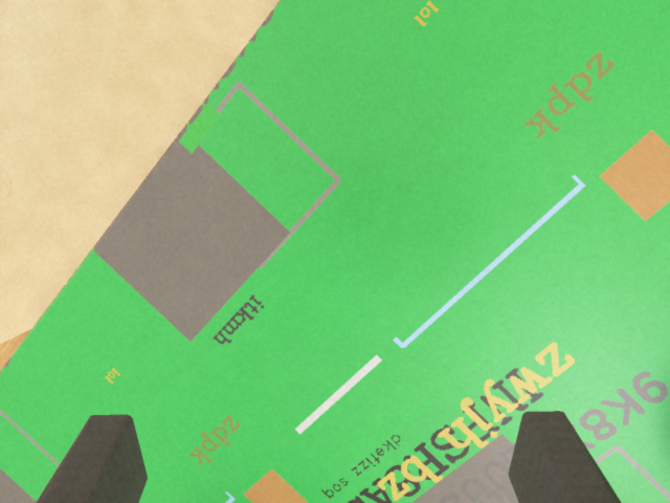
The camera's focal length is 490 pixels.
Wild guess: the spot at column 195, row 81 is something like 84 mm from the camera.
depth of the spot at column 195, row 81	990 mm
